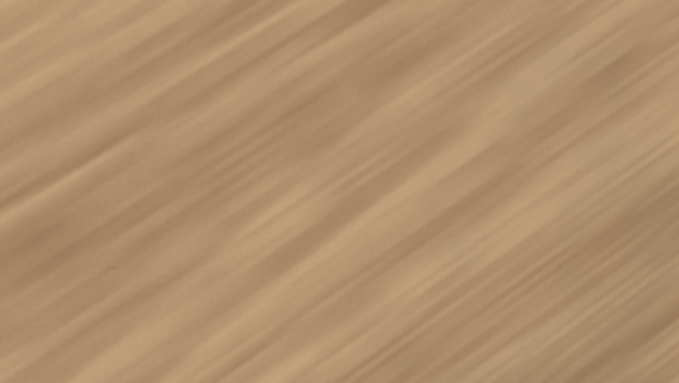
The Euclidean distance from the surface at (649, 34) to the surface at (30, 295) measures 19cm.
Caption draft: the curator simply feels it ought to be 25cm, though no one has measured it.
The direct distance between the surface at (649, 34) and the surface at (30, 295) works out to 19cm.
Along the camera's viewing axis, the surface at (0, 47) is 23cm out.
